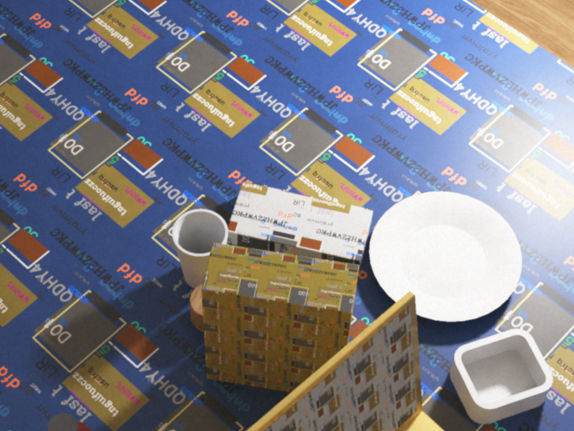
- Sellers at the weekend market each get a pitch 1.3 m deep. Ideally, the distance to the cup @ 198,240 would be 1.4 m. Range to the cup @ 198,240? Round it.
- ~1.6 m
